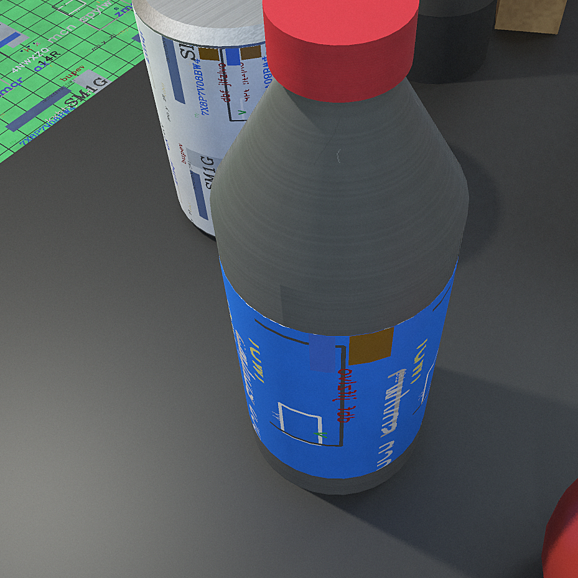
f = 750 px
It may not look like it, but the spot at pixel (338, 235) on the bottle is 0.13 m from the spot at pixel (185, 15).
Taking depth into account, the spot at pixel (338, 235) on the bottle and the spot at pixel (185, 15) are 0.13 m apart.
